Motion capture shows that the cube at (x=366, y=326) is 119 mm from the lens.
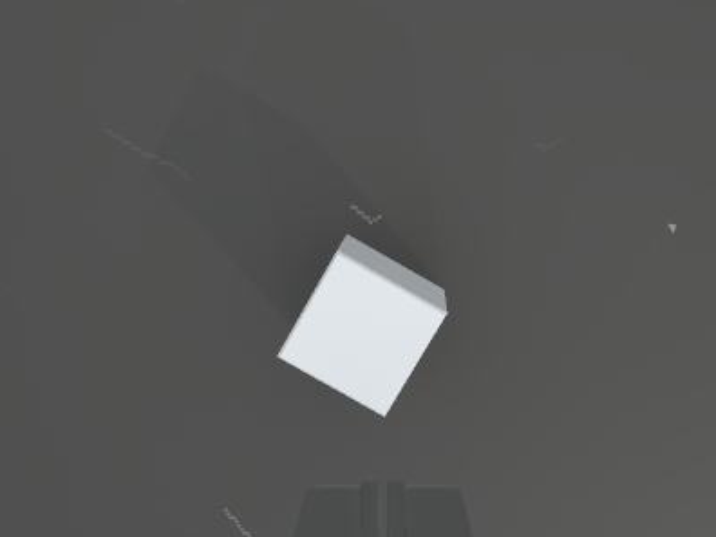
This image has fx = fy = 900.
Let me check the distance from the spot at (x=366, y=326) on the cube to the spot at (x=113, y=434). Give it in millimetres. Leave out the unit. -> 50
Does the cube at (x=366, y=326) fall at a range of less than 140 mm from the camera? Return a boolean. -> True
